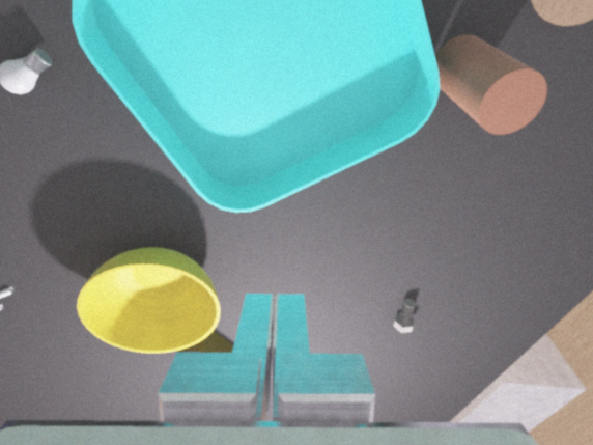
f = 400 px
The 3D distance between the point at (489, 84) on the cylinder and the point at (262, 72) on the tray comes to 17.6 cm.
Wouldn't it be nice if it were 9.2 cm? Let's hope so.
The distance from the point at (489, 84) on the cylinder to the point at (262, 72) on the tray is 17.6 cm.
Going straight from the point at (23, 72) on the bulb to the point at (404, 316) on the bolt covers 50.1 cm.
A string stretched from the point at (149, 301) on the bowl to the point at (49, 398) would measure 28.6 cm.
